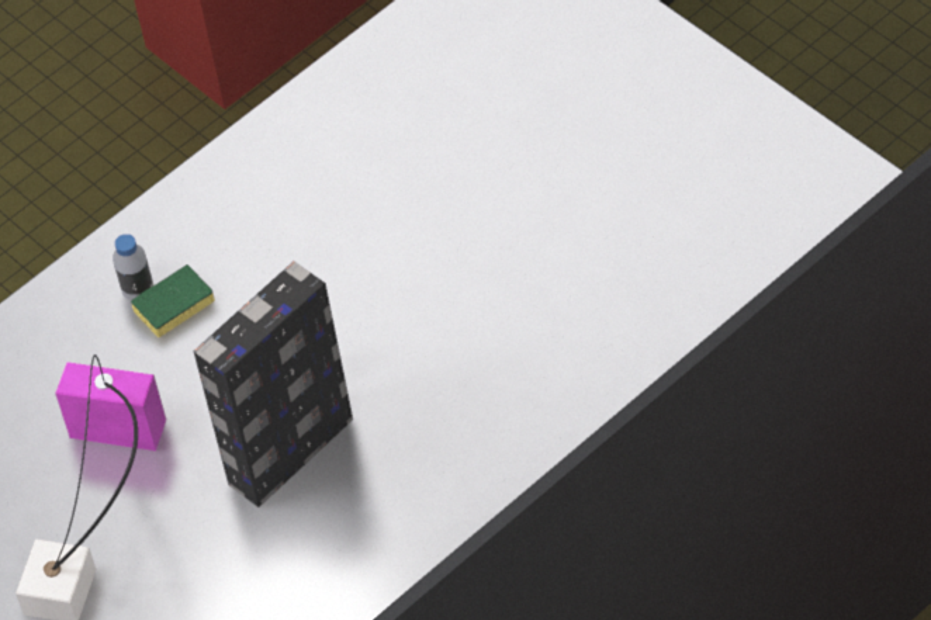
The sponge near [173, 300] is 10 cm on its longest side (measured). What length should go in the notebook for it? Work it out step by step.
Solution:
Physical span ≈ 10.0 cm (given)
So the length is 10.0 cm.
